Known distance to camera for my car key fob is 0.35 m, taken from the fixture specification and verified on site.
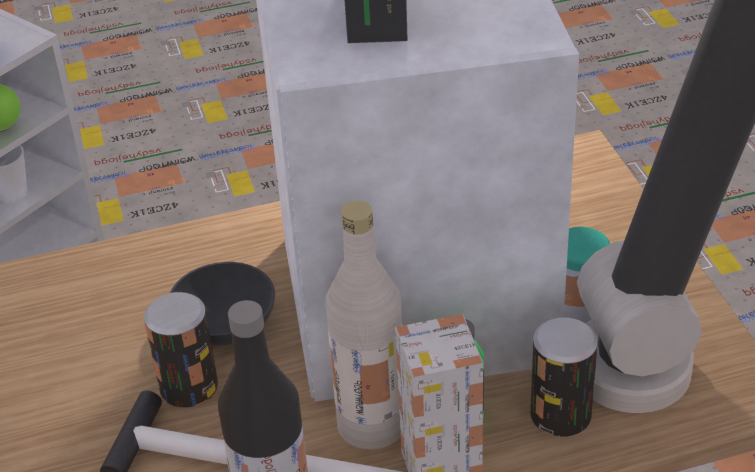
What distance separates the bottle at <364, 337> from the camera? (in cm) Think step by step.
Physical span: about 7.5 cm
Edge pixels: (328, 326), (402, 323)
Span in the image = sqrt((402 - 328)^2 + (326 - 323)^2) = 74 px
Focal length: about 1370 px
Distance = focal length * physical span / span in the image = 1370 * 7.5 / 74 = 138.9 cm
